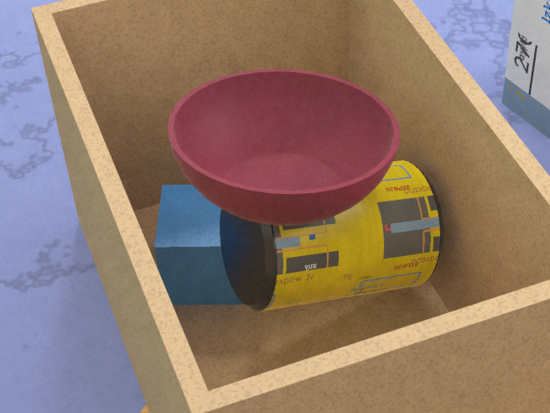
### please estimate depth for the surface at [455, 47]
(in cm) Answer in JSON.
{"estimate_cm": 91.9}

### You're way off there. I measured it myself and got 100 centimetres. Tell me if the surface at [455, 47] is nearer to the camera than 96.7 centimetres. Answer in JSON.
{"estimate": false}

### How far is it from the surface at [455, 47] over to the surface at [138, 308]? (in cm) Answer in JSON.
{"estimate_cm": 47.5}

